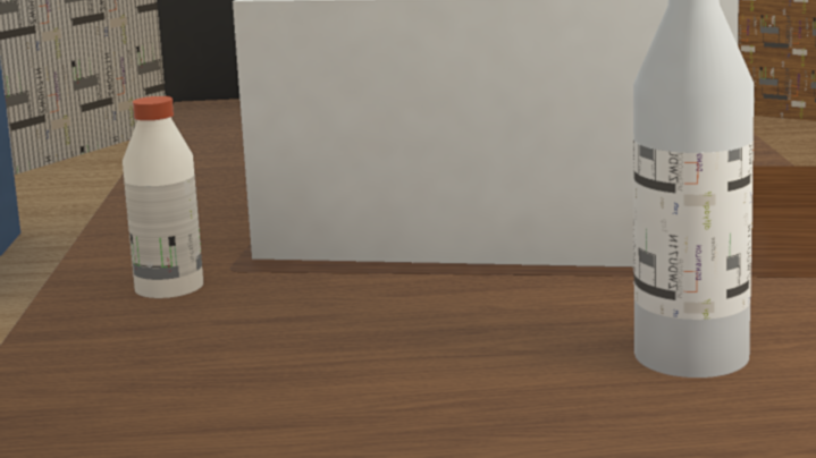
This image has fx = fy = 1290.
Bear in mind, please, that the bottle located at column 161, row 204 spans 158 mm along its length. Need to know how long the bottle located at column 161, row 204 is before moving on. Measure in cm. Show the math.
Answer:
Actual span ≈ 15.8 cm, as given
There's nothing to calculate: the length is 15.8 cm.
